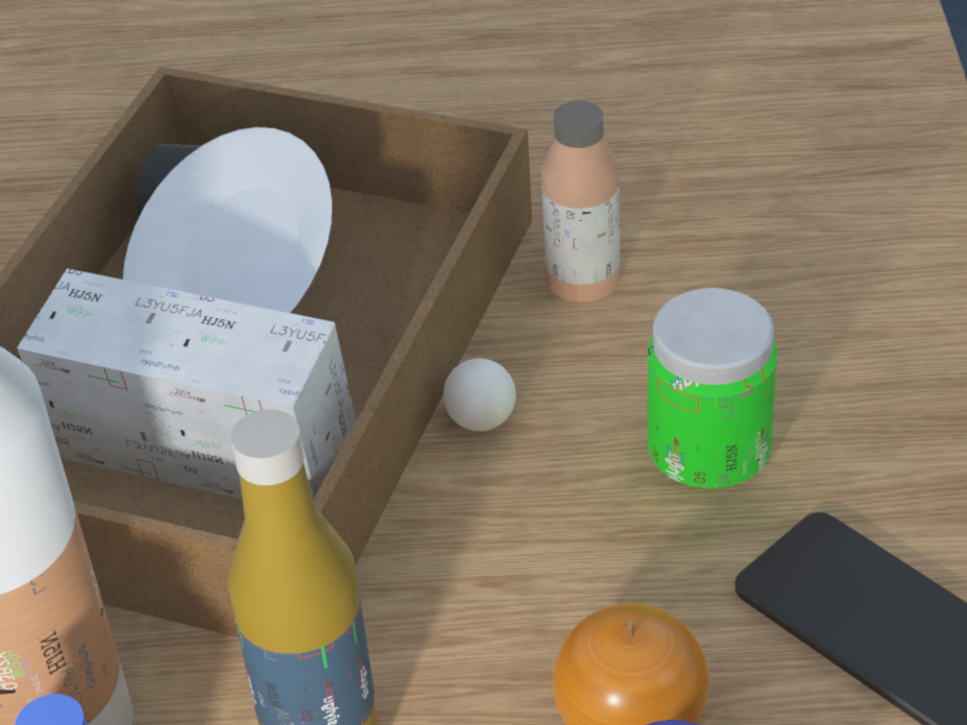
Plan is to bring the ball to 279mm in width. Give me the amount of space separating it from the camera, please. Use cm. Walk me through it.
Real size ≈ 4.1 cm
Edge pixels: (443, 394), (514, 394)
Apparent size = 514 − 443 = 71 px
Focal length ≈ 2020 px
Depth = focal length × real size / apparent size = 2020 × 4.1 / 71 = 116.6 cm
